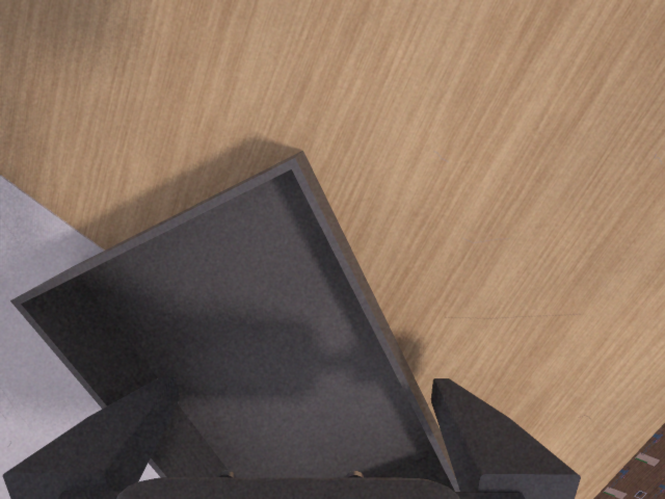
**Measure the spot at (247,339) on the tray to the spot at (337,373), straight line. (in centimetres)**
4.4

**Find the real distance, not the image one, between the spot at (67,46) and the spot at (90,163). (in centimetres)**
4

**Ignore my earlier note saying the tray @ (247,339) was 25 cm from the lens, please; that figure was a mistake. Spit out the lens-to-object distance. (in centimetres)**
16.2

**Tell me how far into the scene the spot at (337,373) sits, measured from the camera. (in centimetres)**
16.8

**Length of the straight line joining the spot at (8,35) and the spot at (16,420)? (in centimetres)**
17.4

